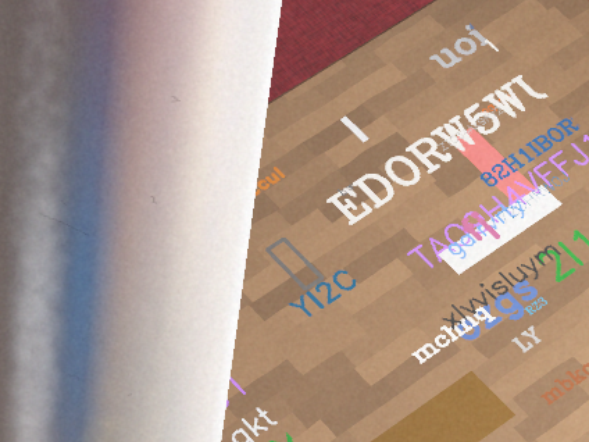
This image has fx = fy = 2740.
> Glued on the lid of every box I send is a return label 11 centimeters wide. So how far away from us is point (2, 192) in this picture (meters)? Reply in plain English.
The camera is 0.592 m from point (2, 192).
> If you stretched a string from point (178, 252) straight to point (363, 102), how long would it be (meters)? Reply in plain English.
They're about 0.49 m apart.
